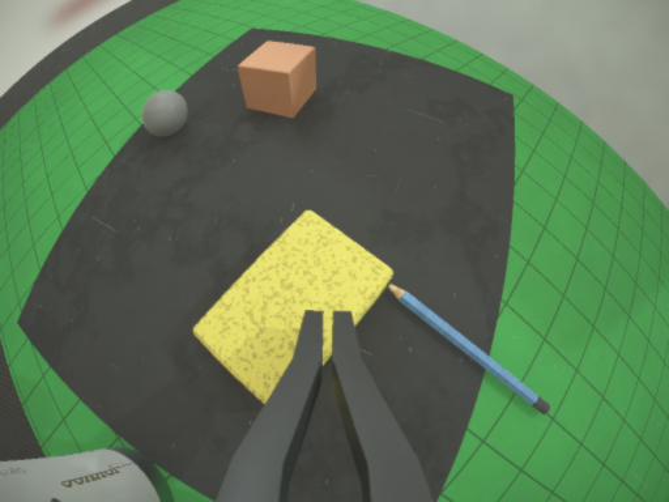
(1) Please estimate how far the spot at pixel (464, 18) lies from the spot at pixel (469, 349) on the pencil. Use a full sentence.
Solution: The segment joining the spot at pixel (469, 349) on the pencil and the spot at pixel (464, 18) has a length of 20.4 inches.
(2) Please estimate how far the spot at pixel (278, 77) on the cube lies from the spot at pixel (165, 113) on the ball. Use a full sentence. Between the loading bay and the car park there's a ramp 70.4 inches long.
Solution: Going straight from the spot at pixel (278, 77) on the cube to the spot at pixel (165, 113) on the ball covers 3.6 inches.
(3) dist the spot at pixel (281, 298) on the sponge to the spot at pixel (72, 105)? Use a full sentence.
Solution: The distance from the spot at pixel (281, 298) on the sponge to the spot at pixel (72, 105) is 16 inches.
